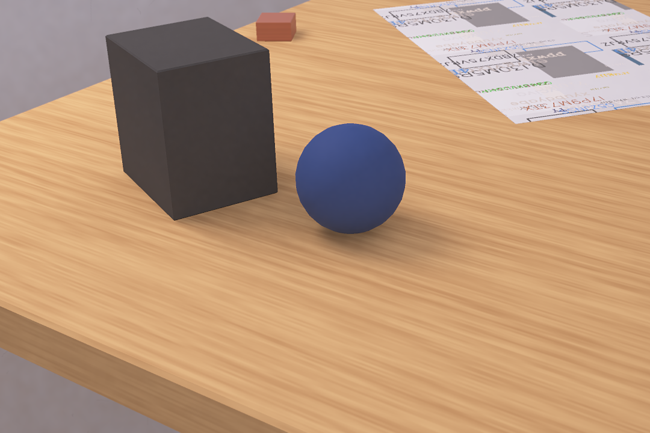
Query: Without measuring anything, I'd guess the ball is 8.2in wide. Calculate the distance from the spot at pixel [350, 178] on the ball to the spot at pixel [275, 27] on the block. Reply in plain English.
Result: That's roughly 14.5in.
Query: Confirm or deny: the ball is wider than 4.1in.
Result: No.
